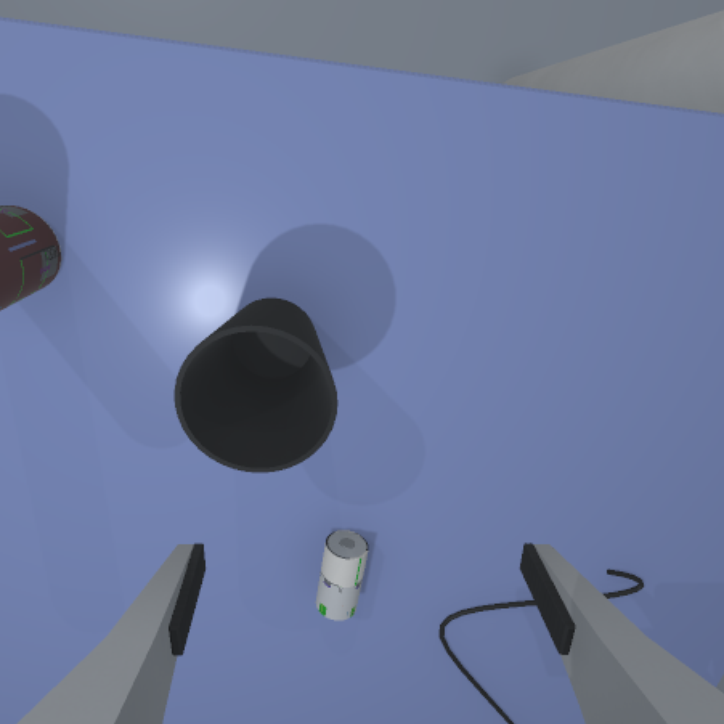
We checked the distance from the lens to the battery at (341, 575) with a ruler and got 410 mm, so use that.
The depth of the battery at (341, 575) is 410 mm.
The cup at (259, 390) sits 363 mm from the camera.
